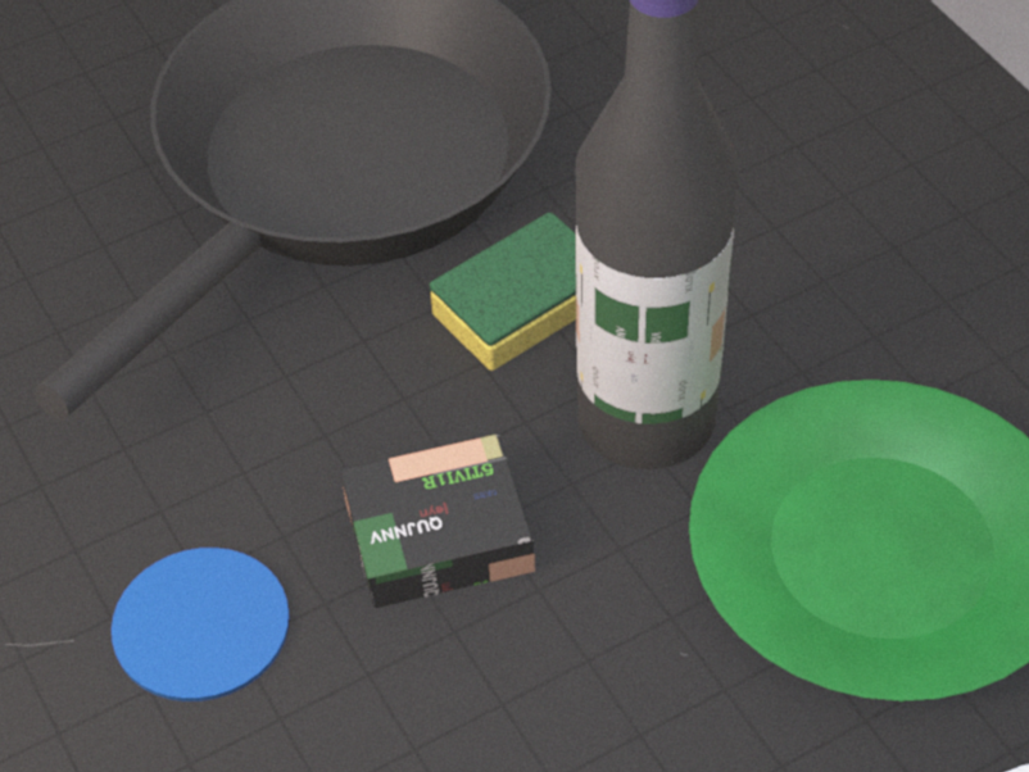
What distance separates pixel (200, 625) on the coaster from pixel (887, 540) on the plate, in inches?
About 14.1 inches, straight-line.
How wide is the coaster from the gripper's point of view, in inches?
3.6 inches wide.
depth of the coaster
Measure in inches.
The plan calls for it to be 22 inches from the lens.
The coaster sits about 37.3 inches away.
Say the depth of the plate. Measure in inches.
Roughly 37.7 inches.
